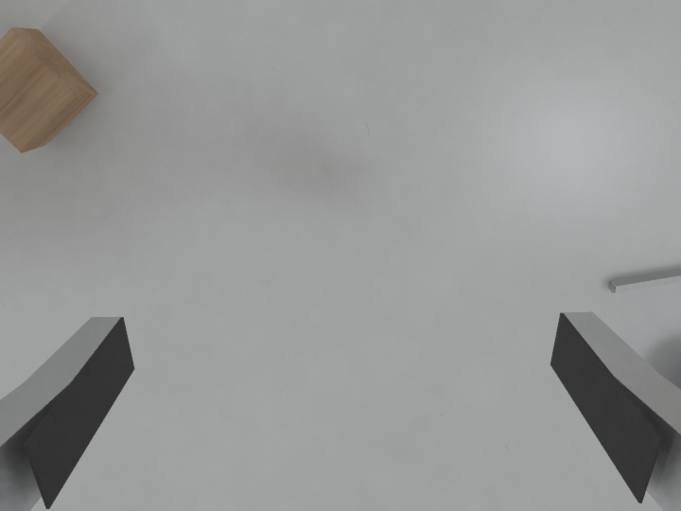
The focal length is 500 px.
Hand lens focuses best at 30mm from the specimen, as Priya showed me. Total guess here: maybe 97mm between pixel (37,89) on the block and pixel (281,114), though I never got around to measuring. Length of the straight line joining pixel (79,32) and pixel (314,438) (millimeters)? 199
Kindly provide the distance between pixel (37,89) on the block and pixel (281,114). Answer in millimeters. 82
